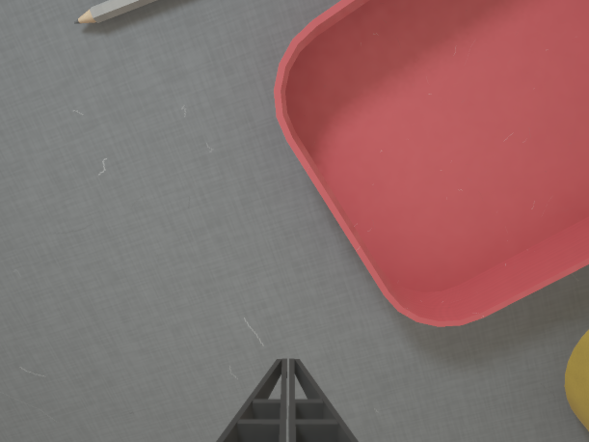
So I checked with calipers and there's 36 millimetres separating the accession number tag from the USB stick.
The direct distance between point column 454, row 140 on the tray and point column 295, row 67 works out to 94 millimetres.
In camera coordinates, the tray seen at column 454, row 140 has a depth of 238 millimetres.
